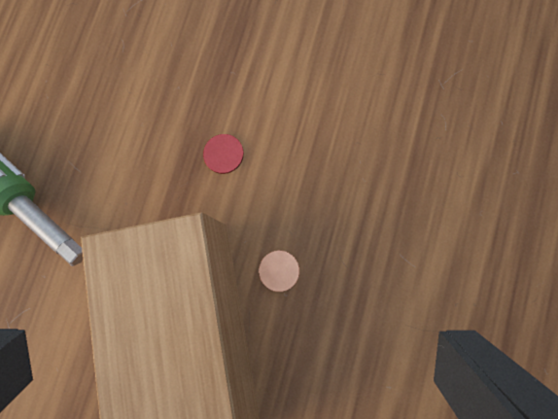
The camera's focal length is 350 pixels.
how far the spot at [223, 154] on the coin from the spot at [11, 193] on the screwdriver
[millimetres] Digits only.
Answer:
106
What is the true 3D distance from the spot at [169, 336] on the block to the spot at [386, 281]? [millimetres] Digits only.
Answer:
104
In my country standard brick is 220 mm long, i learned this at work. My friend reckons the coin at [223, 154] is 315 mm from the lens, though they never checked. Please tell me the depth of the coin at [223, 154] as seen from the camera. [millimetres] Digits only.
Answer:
184
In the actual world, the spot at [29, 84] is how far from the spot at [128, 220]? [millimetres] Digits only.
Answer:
102
